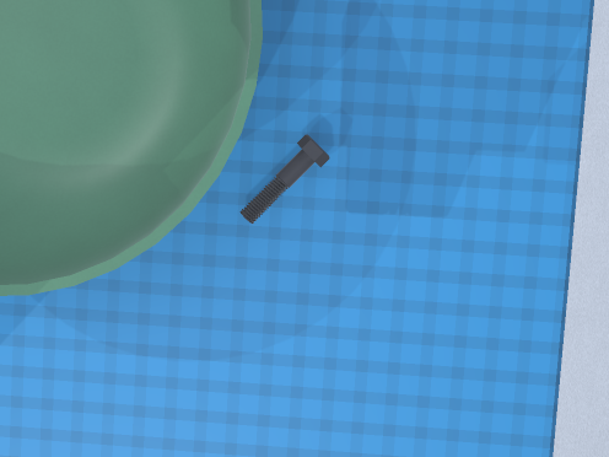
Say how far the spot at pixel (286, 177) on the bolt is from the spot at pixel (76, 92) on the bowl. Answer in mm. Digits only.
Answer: 73
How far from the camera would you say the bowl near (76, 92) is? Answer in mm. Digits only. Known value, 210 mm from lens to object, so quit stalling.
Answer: 210
